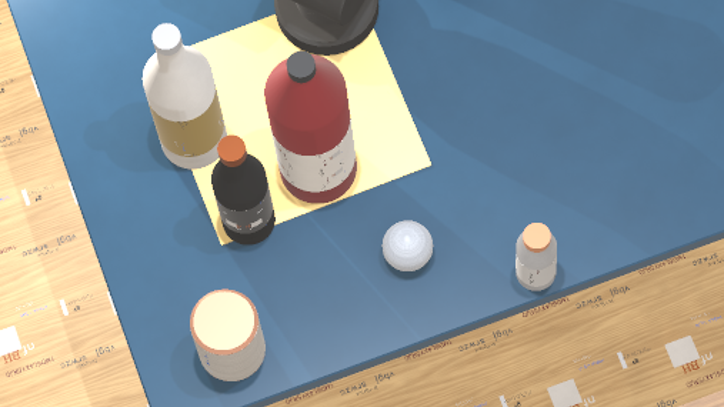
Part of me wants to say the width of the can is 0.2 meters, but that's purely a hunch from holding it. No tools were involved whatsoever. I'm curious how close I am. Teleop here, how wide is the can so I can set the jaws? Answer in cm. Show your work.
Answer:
Distance from the camera ~ 329.4 cm
Opposite edges: (195, 346), (259, 324)
Size in the image = sqrt((259 - 195)**2 + (346 - 324)**2) = 68 px
Focal length ~ 3060 px
Physical size = distance from the camera * size in the image / focal length = 329.4 * 68 / 3060 = 7.3 cm
